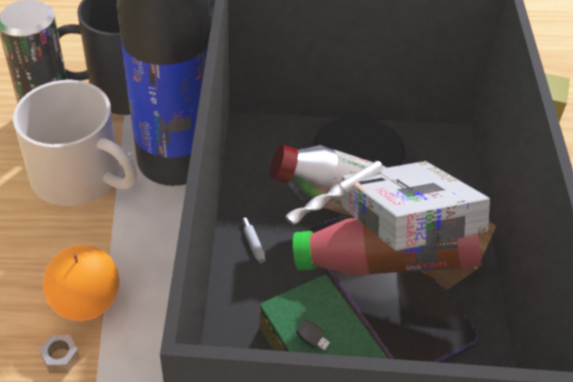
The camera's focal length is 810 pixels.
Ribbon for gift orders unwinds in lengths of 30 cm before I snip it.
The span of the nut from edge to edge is 2.7 cm.
